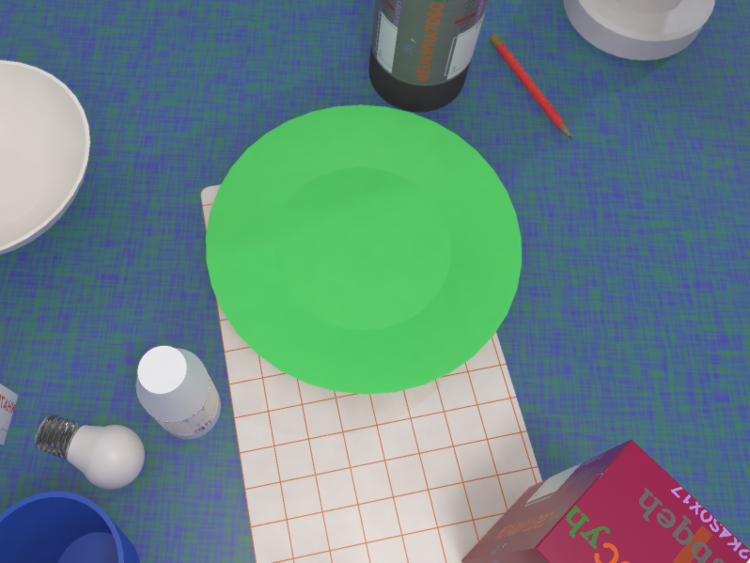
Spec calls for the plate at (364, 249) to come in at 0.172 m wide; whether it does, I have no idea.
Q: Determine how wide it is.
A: The width across the plate at (364, 249) works out to 0.247 m.
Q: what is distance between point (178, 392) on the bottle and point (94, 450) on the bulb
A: The vector from point (178, 392) on the bottle to point (94, 450) on the bulb has a length of 0.091 m.
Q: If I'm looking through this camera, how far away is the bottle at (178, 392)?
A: The camera sees the bottle at (178, 392) at a depth of 0.476 m.
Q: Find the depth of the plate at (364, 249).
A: The range from the camera to the plate at (364, 249) is 0.62 m.
